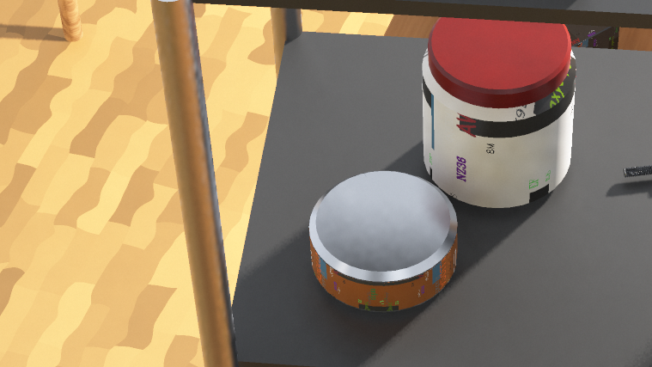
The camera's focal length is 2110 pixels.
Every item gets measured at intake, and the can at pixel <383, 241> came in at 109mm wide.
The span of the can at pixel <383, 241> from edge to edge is 109mm.
